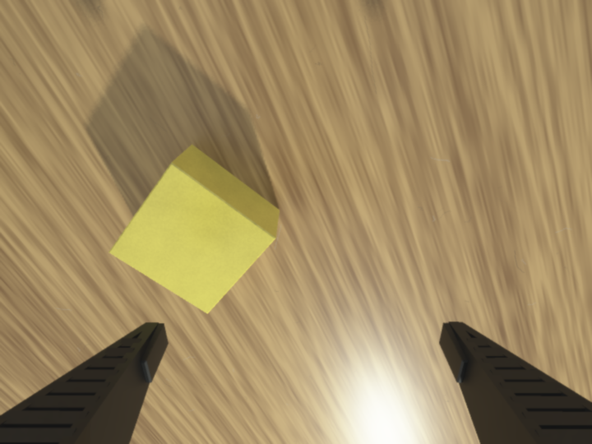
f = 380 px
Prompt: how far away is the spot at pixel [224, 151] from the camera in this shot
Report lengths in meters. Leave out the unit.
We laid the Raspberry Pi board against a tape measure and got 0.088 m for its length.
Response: 0.16

